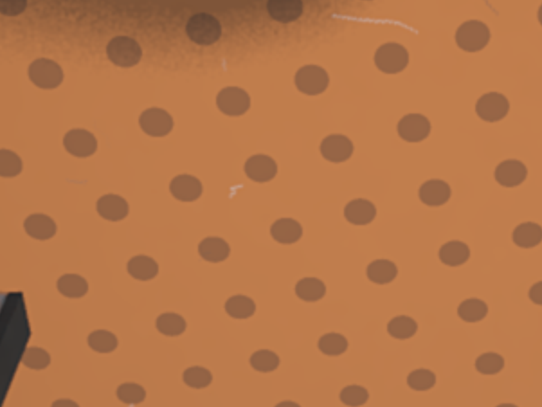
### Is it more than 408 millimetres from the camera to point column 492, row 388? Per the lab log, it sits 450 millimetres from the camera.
Yep.

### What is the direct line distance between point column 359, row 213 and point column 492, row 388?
98 millimetres.

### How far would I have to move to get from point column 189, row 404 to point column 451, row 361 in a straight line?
104 millimetres.

